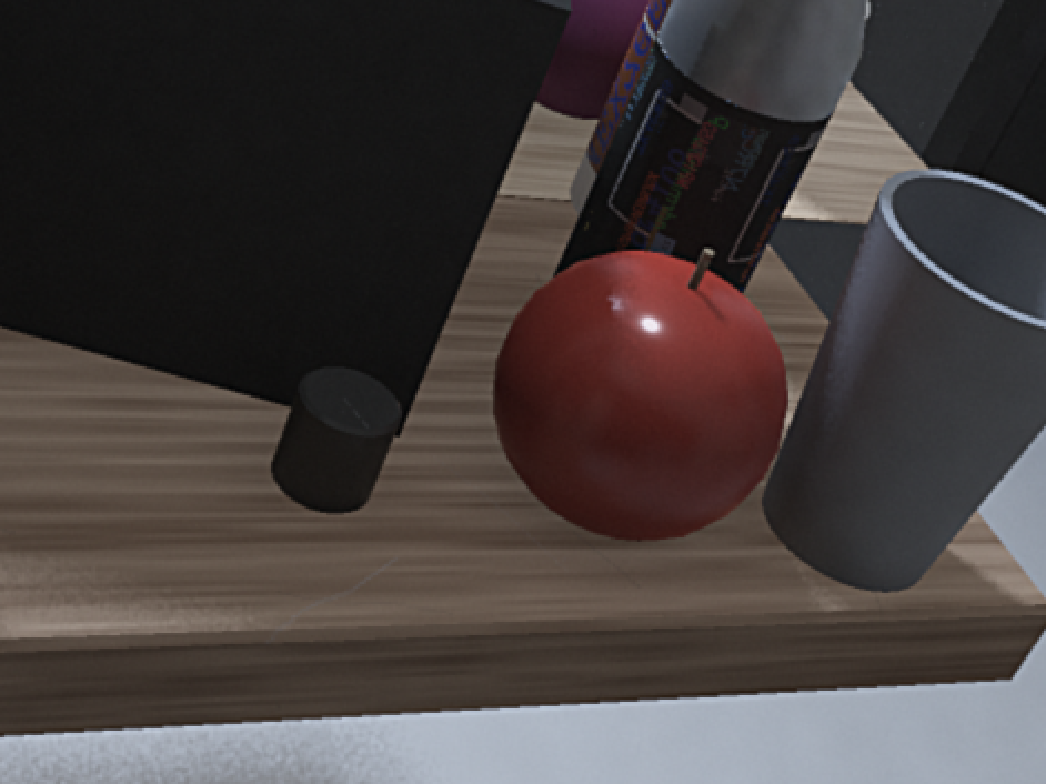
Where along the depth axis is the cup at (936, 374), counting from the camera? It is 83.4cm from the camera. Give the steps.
Depth ~ 83.4 cm (from the question)
Answer: 83.4 cm
